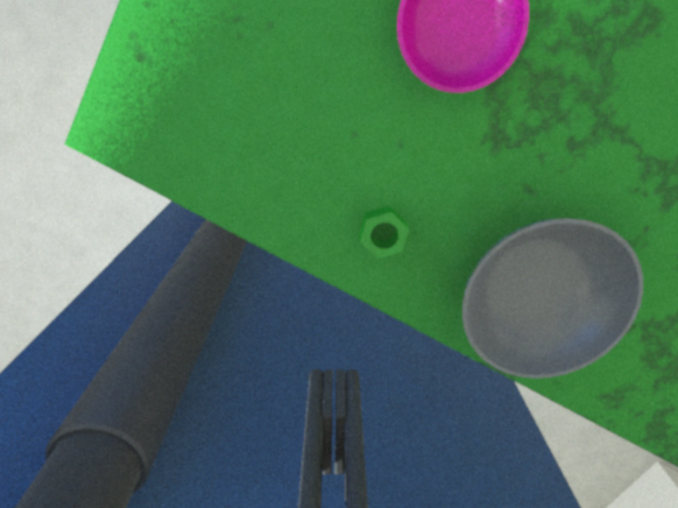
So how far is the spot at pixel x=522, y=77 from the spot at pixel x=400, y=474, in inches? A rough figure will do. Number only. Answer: 24
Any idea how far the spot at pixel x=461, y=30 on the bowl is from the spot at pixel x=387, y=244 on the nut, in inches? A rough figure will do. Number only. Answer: 6
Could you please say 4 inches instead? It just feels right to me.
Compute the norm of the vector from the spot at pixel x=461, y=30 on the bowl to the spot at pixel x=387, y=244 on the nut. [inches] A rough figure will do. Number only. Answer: 6
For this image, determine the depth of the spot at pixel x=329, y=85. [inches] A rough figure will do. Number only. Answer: 13
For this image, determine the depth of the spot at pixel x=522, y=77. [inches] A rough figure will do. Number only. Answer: 13
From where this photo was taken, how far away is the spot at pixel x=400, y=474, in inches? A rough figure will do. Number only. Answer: 29
